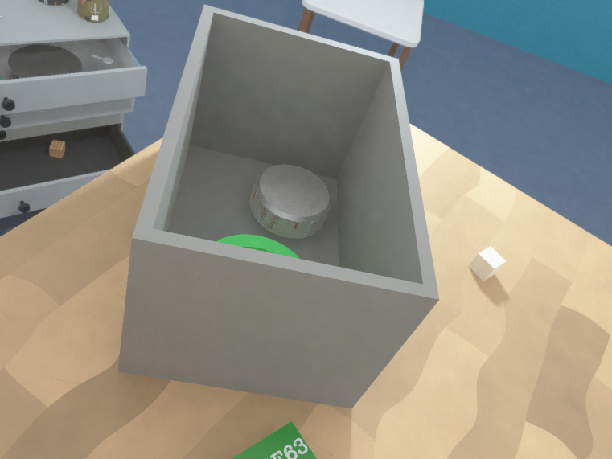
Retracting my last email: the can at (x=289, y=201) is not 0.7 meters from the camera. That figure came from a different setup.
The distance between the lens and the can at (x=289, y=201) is 0.59 meters.
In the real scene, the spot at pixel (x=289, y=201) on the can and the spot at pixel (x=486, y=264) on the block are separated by 0.23 meters, point to point.
